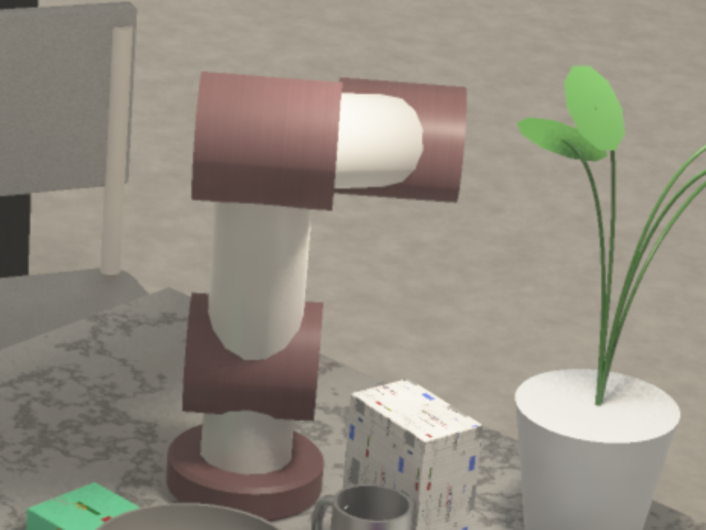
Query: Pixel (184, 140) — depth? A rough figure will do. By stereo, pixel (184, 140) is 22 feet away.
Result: 22 feet
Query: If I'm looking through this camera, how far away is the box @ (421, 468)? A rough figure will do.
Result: 9 feet
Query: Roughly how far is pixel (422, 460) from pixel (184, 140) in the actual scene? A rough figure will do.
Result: 13 feet
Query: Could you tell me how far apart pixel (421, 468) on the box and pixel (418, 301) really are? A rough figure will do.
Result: 10 feet
